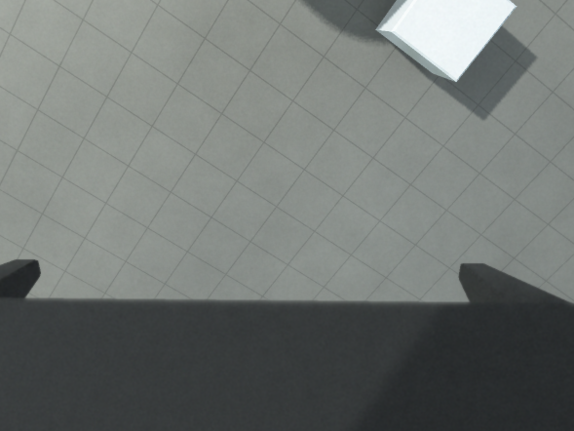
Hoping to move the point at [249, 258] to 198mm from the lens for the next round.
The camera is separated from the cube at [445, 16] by 163mm.
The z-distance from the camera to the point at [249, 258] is 235mm.
